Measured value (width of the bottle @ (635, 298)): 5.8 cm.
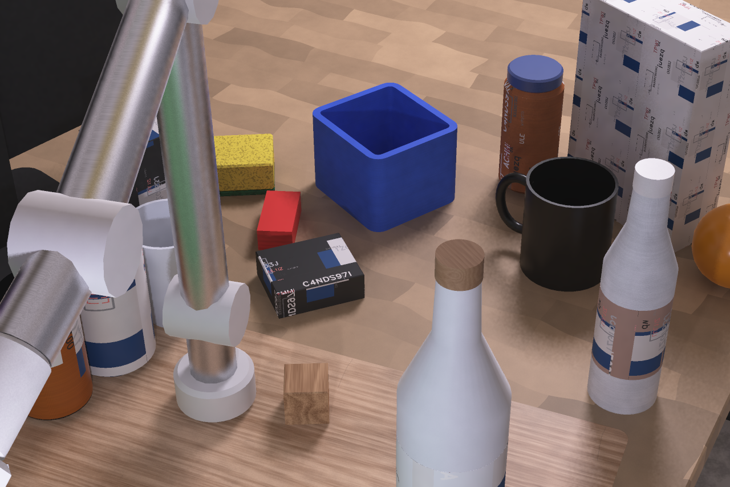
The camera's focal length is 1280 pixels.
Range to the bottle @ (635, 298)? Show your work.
Physical size = 5.8 cm (given)
Opposite edges: (600, 280), (674, 291)
Size in pixels = √((674 − 600)² + (291 − 280)²) = 75 px
Depth = focal length × physical size / size in pixels = 1280 × 5.8 / 75 = 99.0 cm
